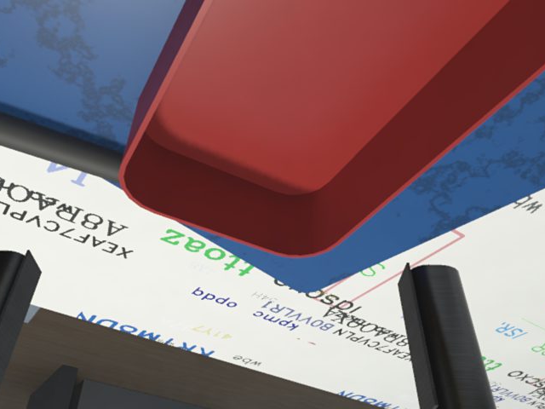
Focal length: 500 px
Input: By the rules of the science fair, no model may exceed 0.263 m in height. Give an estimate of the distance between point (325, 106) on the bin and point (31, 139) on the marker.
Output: 0.165 m
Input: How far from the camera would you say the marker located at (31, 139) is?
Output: 0.278 m
